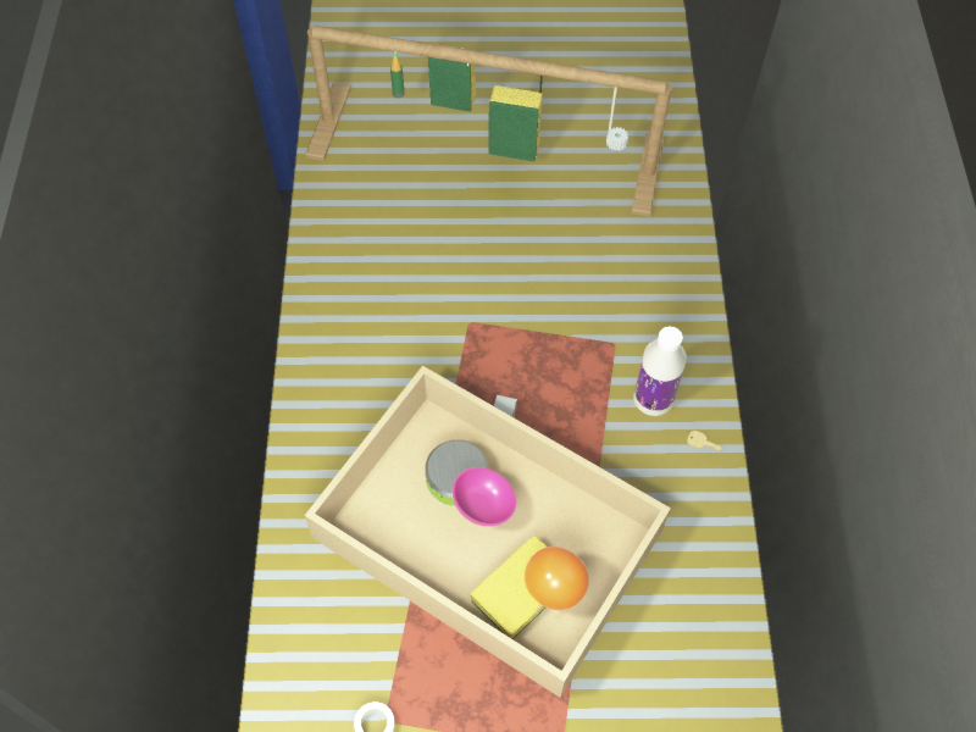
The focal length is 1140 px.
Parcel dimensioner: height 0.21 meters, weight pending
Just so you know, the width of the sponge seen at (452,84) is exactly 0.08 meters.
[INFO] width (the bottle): 0.06 meters
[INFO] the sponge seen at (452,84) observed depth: 1.99 meters
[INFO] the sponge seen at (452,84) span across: 0.08 meters
